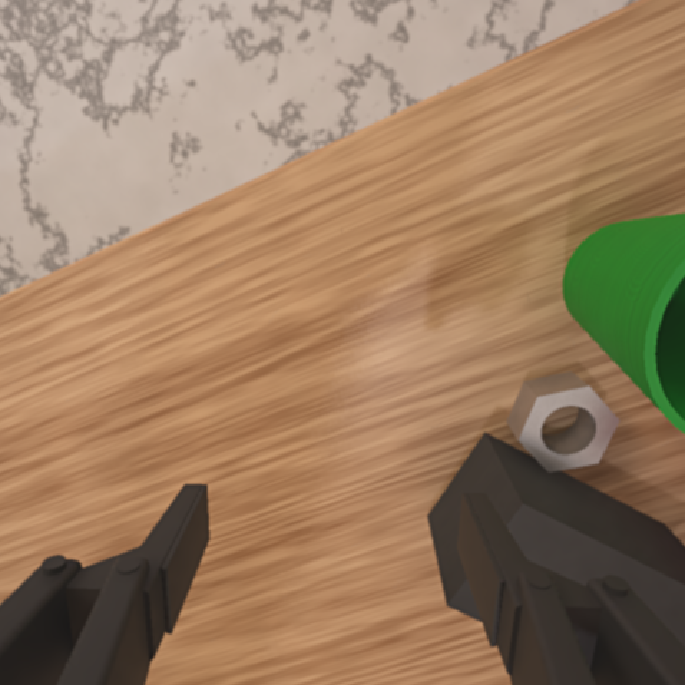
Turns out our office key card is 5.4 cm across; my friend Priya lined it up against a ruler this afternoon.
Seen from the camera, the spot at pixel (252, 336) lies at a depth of 25.1 cm.
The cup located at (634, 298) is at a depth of 16.3 cm.
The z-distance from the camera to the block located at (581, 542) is 20.5 cm.
